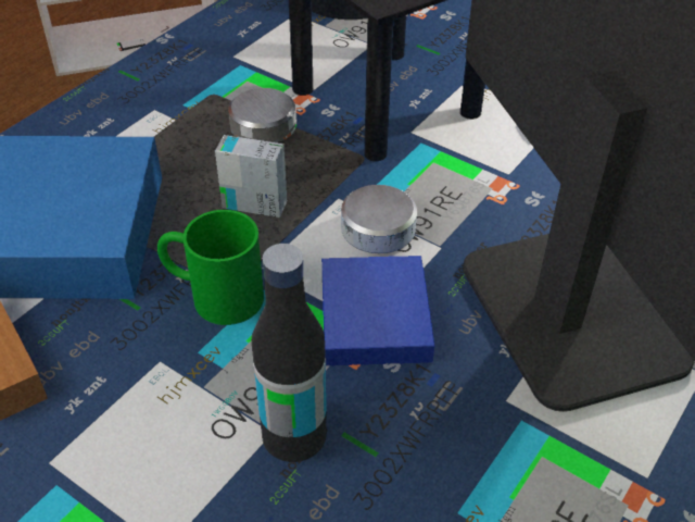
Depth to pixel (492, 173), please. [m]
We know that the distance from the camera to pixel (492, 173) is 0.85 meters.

0.85 meters

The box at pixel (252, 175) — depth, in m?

0.77 meters

